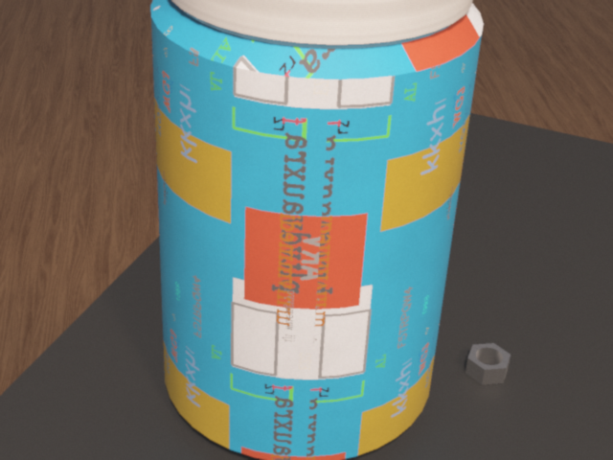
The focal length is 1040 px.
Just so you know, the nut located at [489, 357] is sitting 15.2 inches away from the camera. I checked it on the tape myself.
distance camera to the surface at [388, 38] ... 10.3 inches
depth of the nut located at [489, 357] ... 15.2 inches
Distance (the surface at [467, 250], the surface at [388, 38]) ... 8.1 inches
